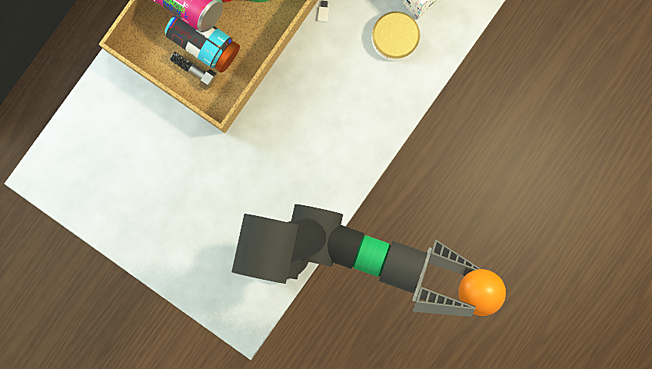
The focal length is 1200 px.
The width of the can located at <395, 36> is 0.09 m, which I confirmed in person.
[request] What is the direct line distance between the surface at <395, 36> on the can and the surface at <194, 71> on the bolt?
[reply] 0.38 m.
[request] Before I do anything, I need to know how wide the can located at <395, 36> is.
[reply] 0.09 m.
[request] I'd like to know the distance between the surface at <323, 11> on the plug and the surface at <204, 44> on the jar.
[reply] 0.24 m.
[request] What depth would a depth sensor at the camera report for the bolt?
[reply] 2.26 m.
